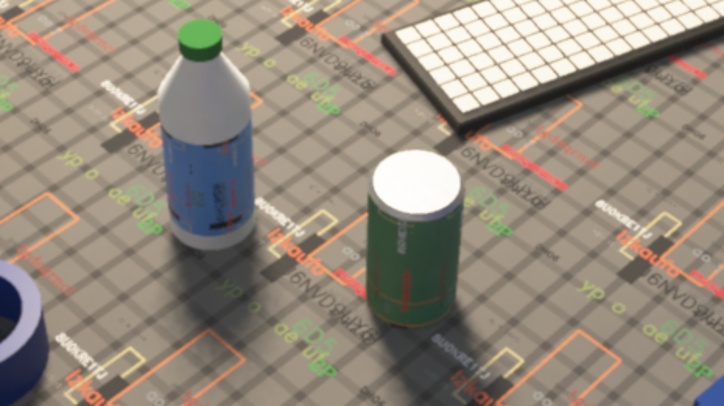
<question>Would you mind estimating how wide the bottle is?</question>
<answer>6.3cm</answer>
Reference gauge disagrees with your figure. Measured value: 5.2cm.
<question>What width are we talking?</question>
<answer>5.2cm</answer>
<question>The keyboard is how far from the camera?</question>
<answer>112.8cm</answer>
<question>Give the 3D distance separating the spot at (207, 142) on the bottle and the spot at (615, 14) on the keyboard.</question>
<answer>35.4cm</answer>
